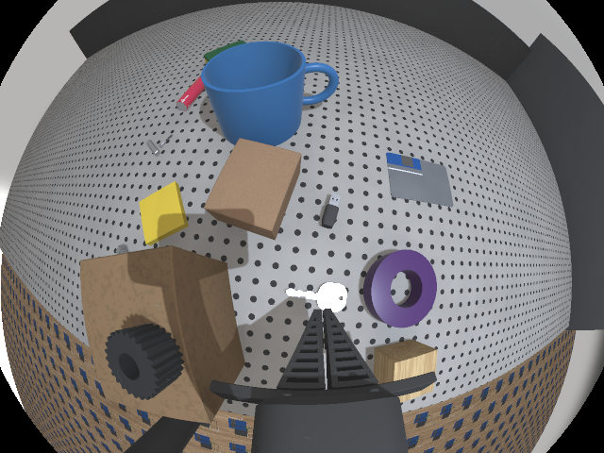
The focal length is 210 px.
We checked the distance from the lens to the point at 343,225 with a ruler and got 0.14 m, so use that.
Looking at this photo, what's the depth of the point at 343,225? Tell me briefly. From what you told me, 0.14 m.
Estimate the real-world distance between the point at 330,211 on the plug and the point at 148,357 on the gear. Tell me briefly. Straight line: 0.121 m.
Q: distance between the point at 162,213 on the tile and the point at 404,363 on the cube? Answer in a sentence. I get 0.186 m.
